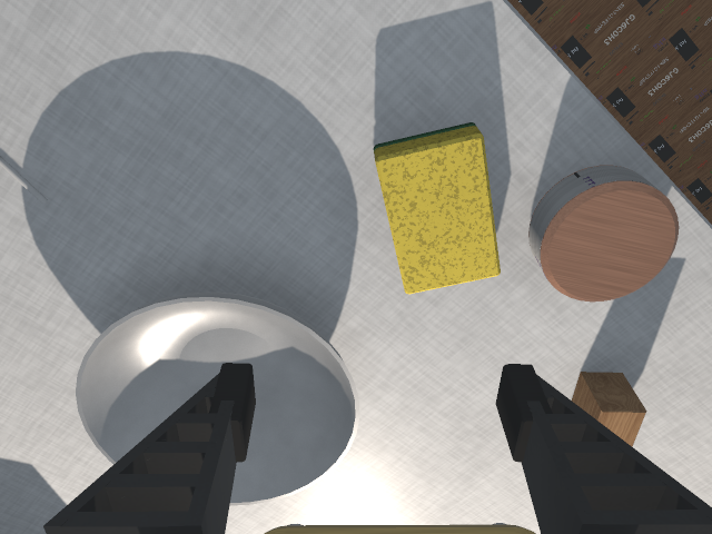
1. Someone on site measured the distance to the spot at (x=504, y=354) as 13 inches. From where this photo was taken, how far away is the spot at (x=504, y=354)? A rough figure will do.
It's 13 inches away.
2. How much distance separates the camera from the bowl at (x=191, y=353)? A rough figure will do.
That's 13 inches.
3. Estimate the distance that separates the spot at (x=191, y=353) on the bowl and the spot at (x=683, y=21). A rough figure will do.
I get 37 inches.
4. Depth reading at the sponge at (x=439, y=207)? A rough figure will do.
10 inches from the camera.
